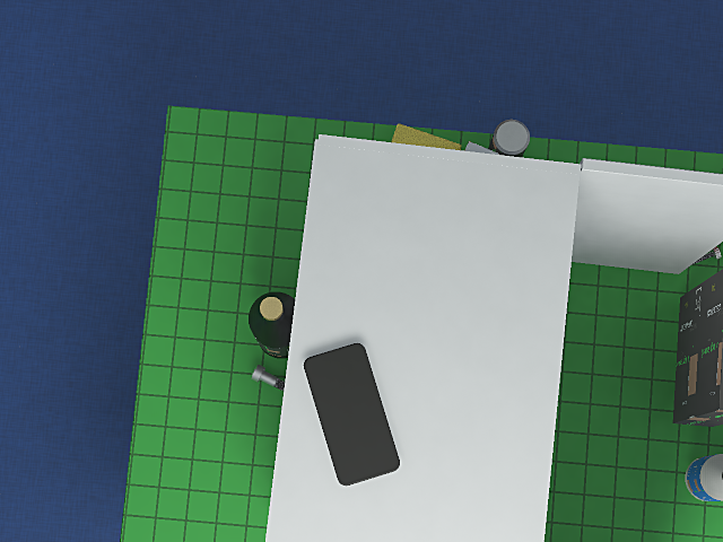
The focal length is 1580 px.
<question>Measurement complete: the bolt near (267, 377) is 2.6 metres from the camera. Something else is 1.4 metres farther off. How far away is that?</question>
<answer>That would be 4 metres.</answer>
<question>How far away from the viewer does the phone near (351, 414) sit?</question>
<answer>The depth is 1.93 metres.</answer>
